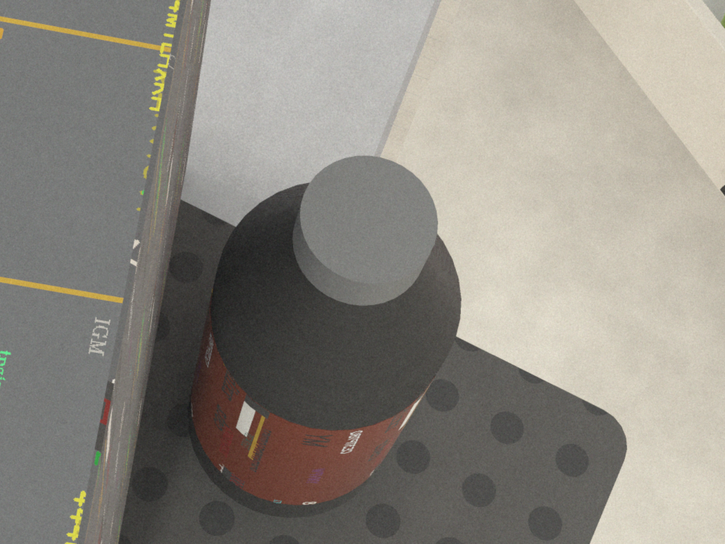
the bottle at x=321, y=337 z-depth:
38.2 cm
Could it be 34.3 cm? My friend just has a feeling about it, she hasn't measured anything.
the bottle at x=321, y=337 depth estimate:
38.2 cm
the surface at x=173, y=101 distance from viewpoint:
24.9 cm
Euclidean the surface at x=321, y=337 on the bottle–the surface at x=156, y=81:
16.7 cm
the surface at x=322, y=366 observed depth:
38.7 cm
